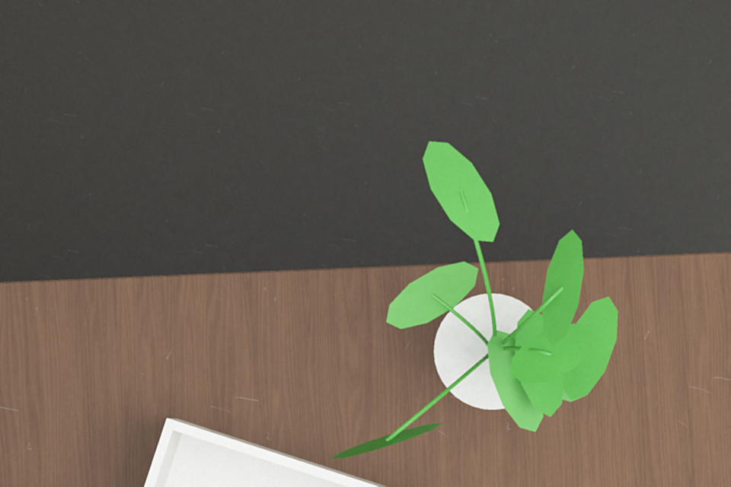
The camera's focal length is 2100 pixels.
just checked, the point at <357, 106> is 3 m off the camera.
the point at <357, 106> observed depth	3 m.
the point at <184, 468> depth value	2.24 m.
